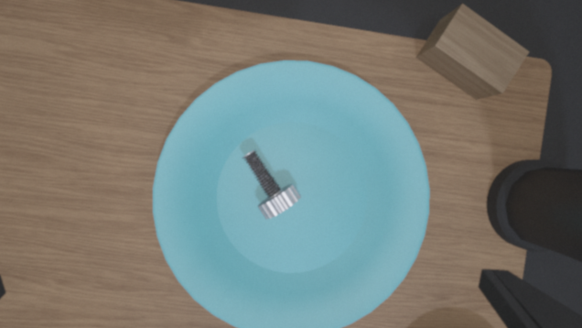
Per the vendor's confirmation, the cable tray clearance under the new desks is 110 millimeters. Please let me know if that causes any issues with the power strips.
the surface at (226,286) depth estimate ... 361 millimeters
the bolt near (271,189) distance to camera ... 348 millimeters
